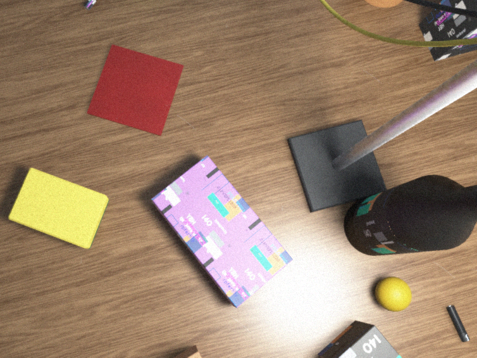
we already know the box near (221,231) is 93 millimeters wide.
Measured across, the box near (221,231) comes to 93 millimeters.
